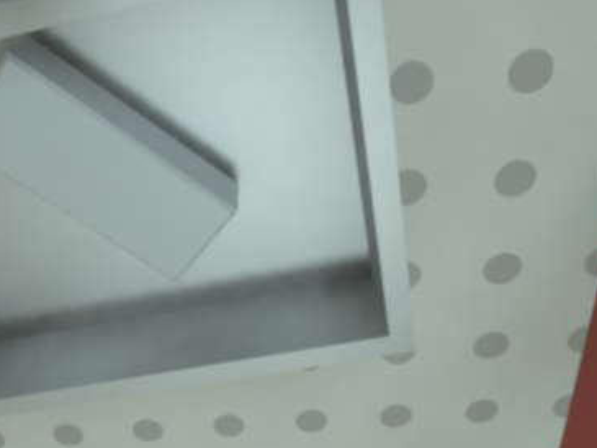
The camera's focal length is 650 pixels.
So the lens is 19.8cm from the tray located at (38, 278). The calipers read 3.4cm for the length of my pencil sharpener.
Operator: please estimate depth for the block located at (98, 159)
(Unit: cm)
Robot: 16.1
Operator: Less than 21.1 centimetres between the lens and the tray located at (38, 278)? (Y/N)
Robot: Y.
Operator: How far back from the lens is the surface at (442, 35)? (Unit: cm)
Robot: 17.5
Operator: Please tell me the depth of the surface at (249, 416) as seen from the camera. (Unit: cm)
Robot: 23.5
